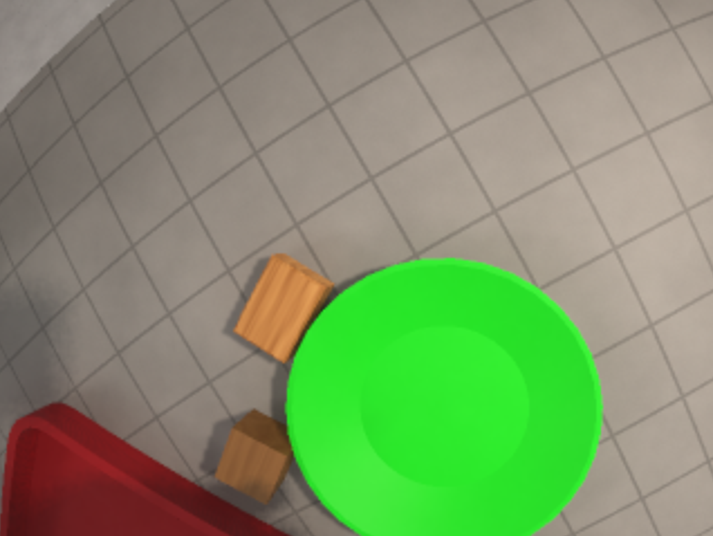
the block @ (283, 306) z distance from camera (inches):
10
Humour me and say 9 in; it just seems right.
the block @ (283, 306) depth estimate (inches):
10
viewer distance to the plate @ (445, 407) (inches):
11
